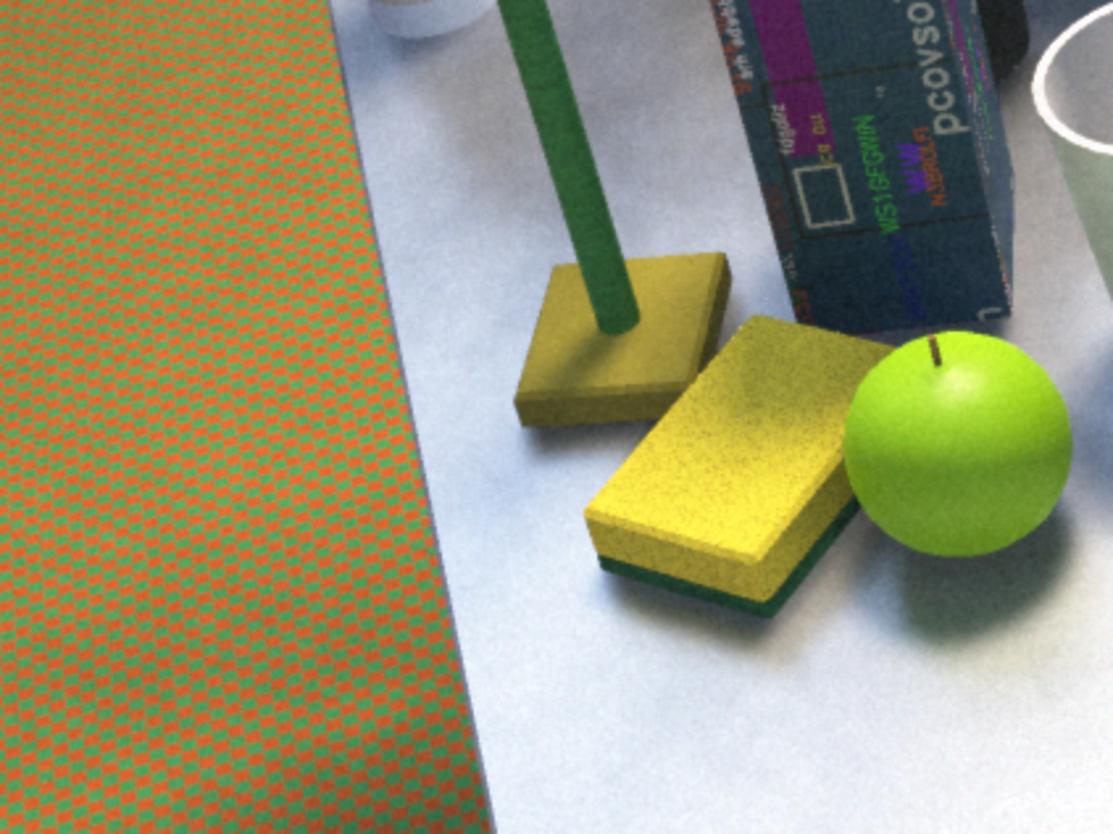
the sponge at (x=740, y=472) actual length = 3.9 inches
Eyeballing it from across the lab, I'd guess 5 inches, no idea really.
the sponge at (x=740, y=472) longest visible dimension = 3.9 inches
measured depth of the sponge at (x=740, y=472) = 42.4 inches
